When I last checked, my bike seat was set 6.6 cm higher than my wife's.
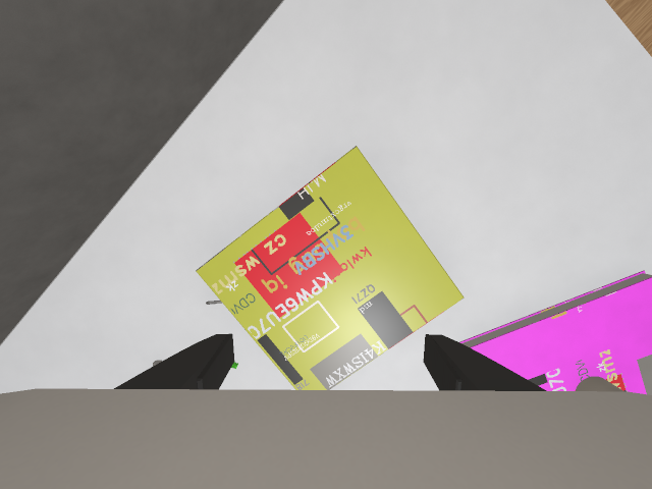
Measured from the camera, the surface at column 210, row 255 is 24.1 cm away.
